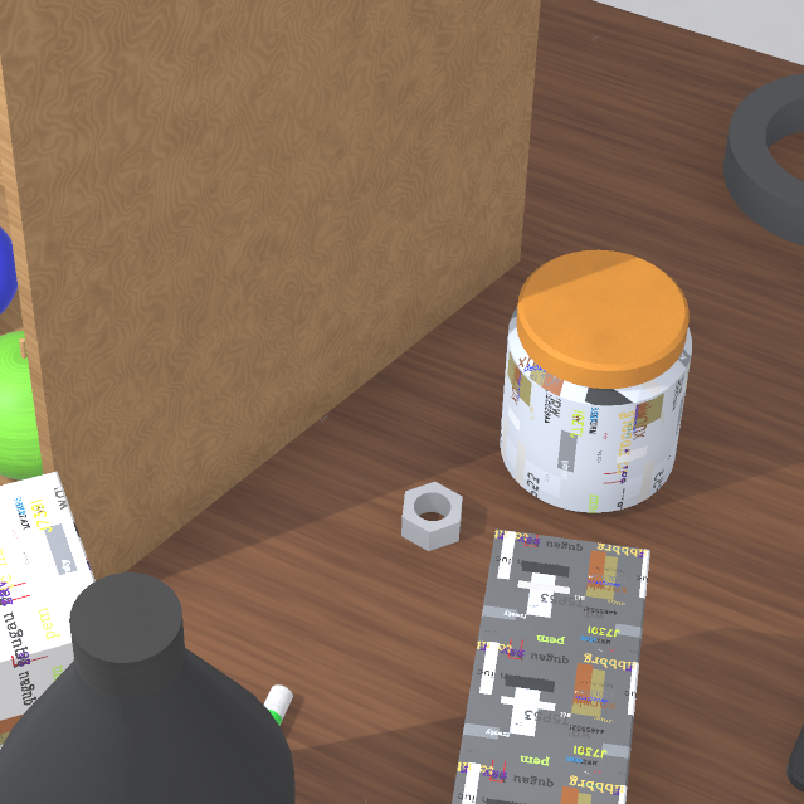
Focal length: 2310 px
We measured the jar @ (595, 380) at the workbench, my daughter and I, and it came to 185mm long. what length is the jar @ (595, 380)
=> 185mm.
